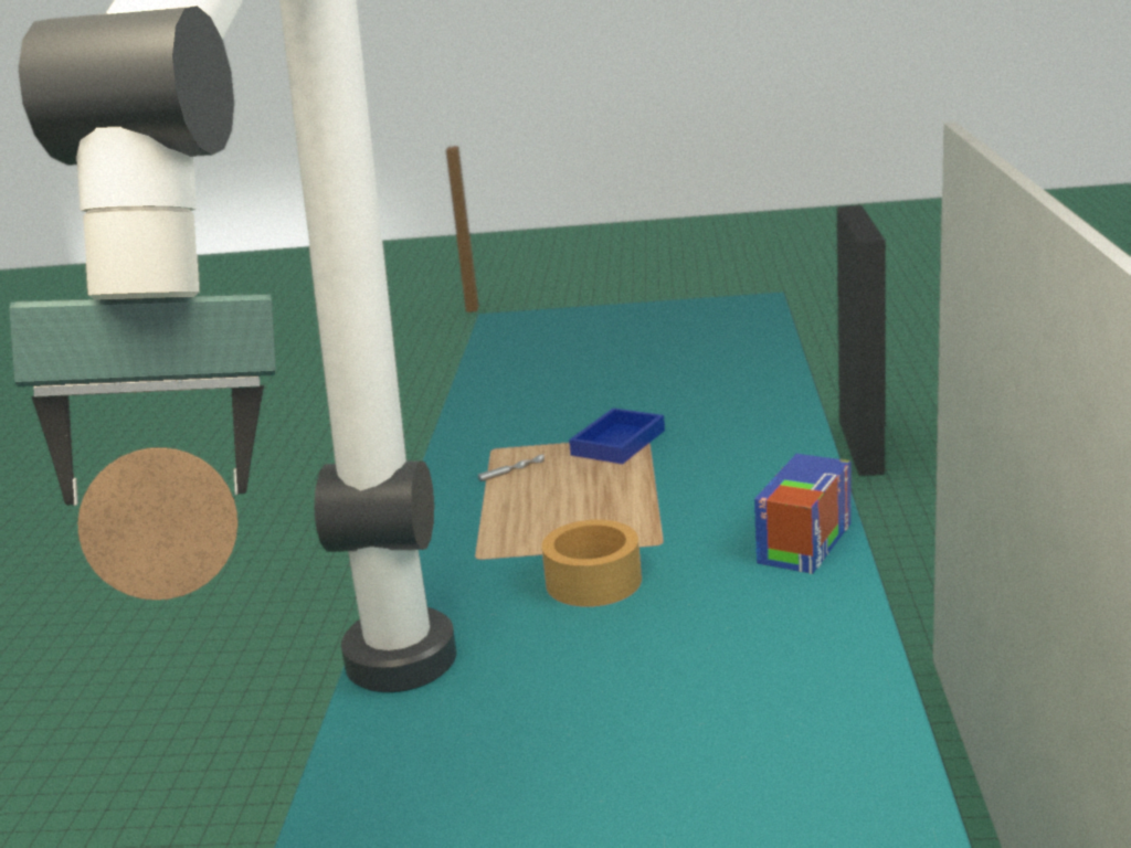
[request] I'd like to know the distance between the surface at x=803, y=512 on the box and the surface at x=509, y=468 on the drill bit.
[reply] around 17.7 inches
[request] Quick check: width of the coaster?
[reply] around 3.5 inches
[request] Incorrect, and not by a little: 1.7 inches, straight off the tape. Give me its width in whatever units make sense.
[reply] 1.7 inches
